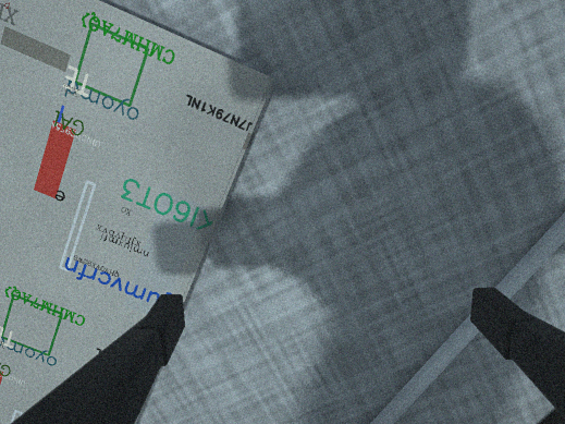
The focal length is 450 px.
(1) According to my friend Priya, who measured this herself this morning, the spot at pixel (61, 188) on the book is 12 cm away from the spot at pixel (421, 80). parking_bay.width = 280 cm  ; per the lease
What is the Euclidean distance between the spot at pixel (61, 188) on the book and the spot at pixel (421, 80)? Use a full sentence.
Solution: In the real scene, the spot at pixel (61, 188) on the book and the spot at pixel (421, 80) are separated by 12 cm, point to point.
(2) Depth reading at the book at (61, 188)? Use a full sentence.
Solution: In camera coordinates, the book at (61, 188) has a depth of 14.3 cm.
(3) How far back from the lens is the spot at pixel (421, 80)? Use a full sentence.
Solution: The distance between the lens and the spot at pixel (421, 80) is 14.8 cm.
